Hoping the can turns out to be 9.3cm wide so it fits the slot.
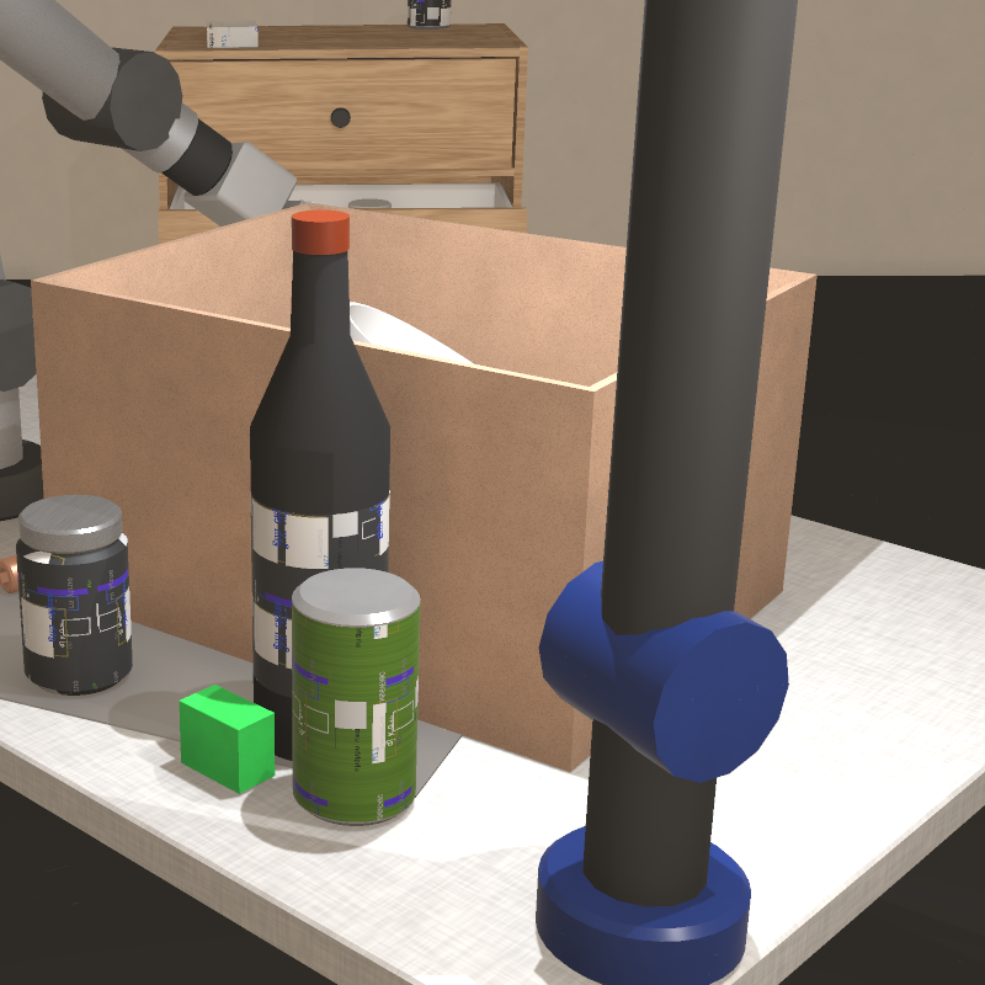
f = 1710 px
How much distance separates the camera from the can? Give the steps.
Physical span ≈ 6.4 cm
Endpoints: (292, 696), (418, 696)
Apparent span = 418 - 292 = 126 px
Distance = focal length × physical span / apparent span = 1710 × 6.4 / 126 = 86.9 cm
